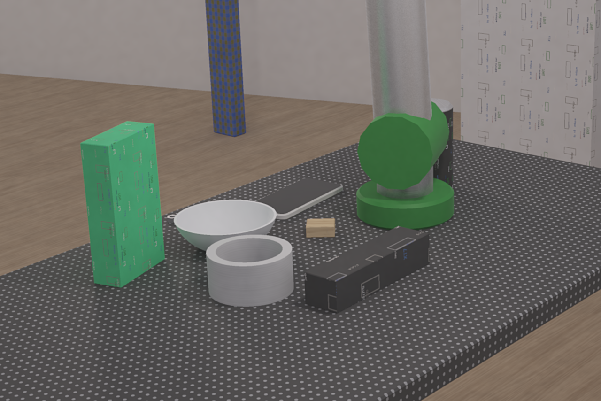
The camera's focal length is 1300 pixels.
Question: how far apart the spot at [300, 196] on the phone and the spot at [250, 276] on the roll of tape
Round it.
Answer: 0.3 m

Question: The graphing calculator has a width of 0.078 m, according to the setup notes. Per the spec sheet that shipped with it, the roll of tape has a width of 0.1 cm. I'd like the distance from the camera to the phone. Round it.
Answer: 1.7 m

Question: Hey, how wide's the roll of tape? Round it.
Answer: 0.1 cm can't be right. It looks like about 0.1 m.

